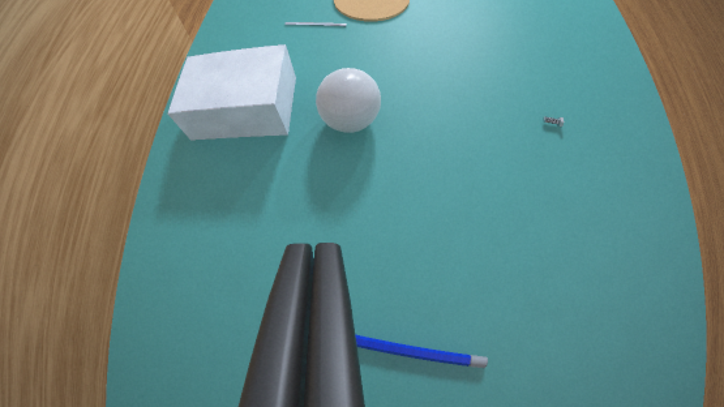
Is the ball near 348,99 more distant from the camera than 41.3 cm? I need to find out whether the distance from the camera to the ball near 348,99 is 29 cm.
no
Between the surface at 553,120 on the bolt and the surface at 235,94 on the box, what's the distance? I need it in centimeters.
about 30.1 cm
